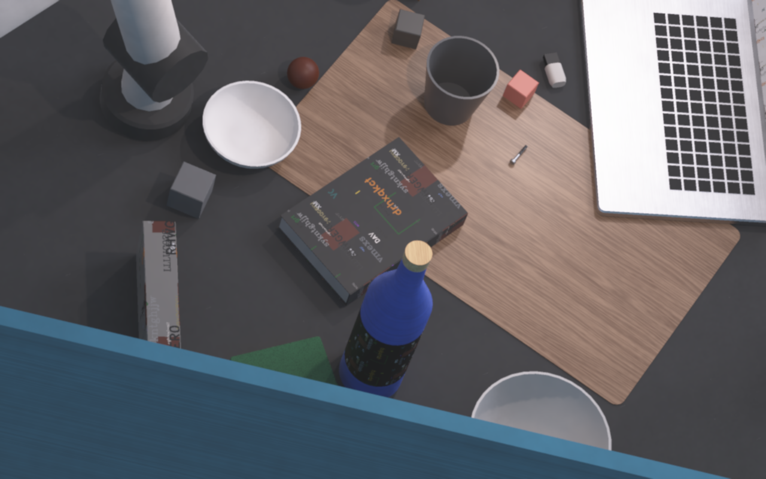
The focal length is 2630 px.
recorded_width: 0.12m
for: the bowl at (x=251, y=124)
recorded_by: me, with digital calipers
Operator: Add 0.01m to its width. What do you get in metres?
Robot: 0.13m
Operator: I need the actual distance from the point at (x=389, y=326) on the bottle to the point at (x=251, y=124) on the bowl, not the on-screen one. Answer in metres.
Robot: 0.43m
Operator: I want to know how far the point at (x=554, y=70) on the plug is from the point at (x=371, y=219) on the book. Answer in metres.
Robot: 0.35m
